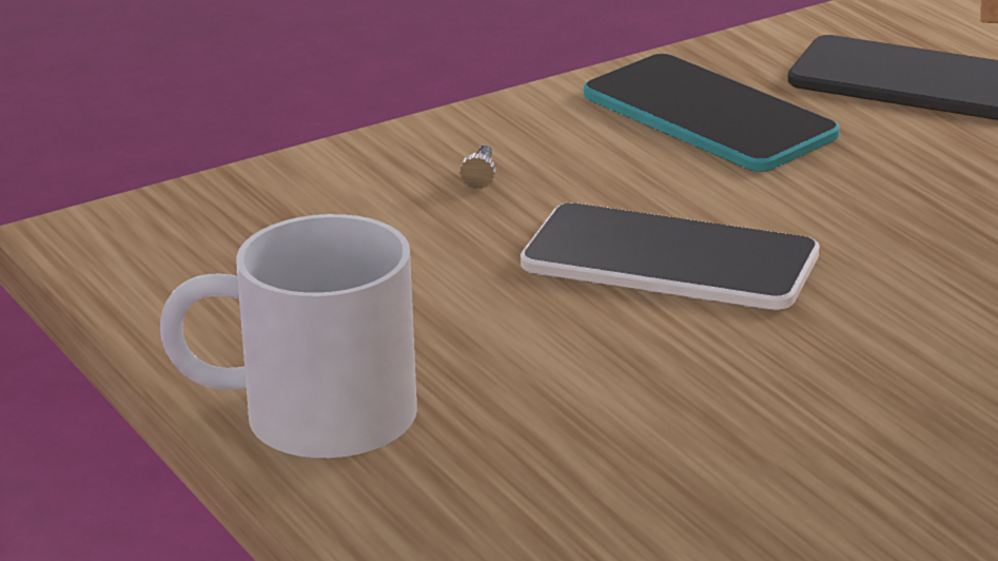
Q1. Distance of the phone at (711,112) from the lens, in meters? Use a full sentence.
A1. The depth at the phone at (711,112) is 1.448 metres.

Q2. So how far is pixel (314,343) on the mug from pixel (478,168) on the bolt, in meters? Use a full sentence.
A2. Between pixel (314,343) on the mug and pixel (478,168) on the bolt, the distance is 0.277 metres.

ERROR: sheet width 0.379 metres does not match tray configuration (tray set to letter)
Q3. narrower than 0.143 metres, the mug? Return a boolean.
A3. true

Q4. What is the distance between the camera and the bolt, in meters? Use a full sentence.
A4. Relative to the camera, the bolt sits at a depth of 1.372 metres.

